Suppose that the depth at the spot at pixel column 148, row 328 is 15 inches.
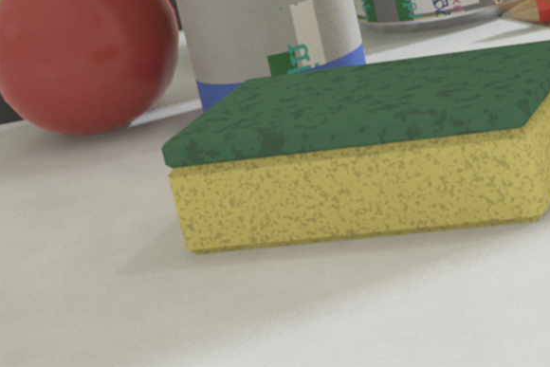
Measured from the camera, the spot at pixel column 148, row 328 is 15 inches away.
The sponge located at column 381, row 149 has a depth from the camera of 15.6 inches.
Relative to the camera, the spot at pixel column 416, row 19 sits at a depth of 23.2 inches.
